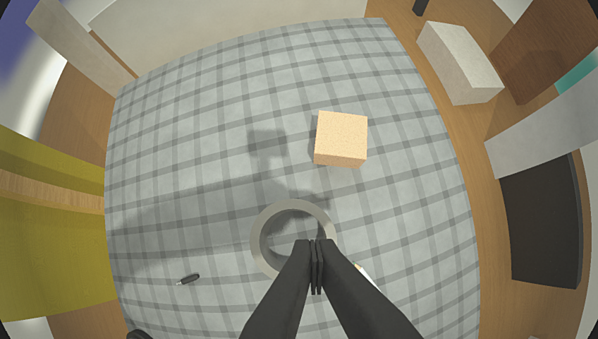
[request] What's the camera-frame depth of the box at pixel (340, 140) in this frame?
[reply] Estimated at 24.6 centimetres.
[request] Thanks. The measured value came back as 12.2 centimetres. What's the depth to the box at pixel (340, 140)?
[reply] According to the information above, 12.2 centimetres.
